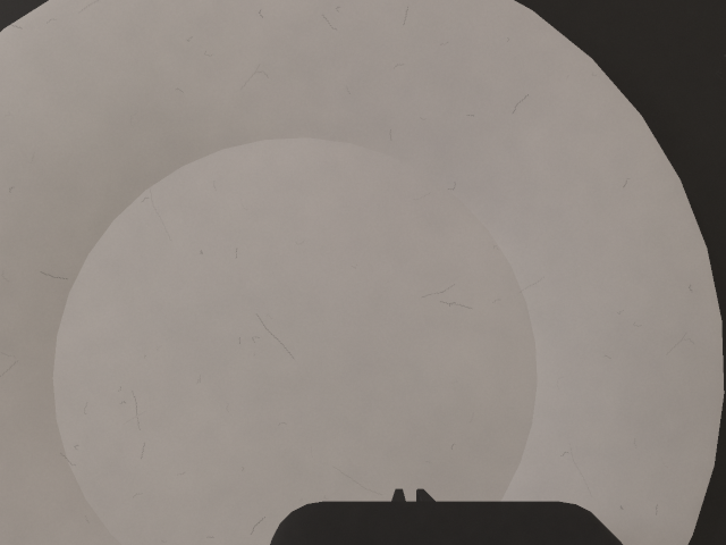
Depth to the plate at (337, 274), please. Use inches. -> About 7.1 inches.
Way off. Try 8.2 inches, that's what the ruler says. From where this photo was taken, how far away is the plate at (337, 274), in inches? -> 8.2 inches.
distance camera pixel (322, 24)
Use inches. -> 7.7 inches from the camera.
